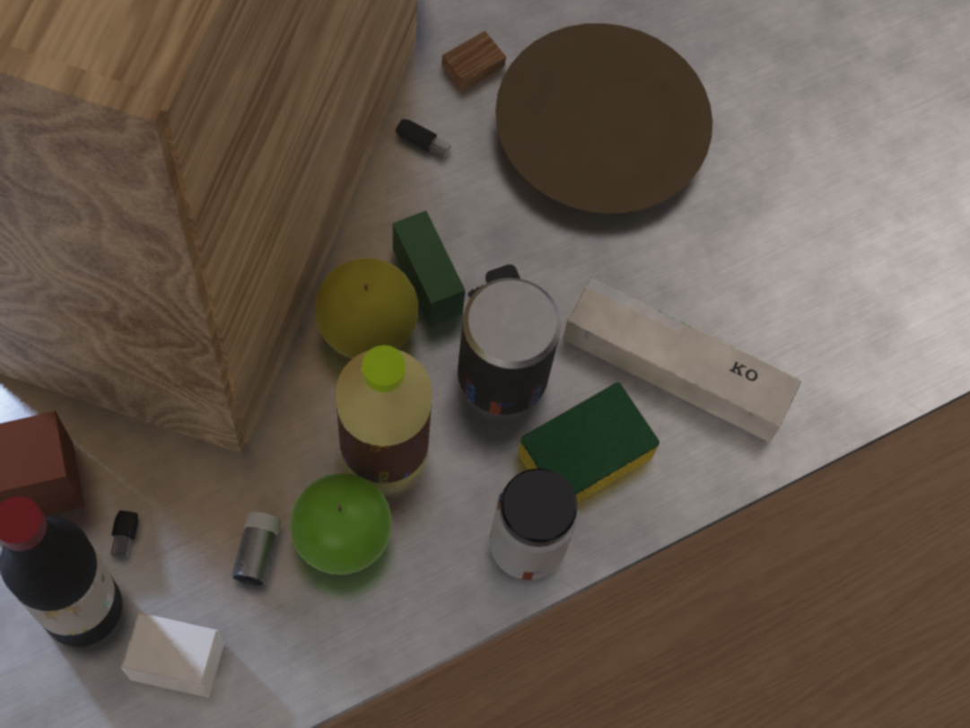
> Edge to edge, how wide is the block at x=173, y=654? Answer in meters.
0.065 m
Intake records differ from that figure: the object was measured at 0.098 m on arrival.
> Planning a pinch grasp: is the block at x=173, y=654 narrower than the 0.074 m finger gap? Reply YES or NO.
NO
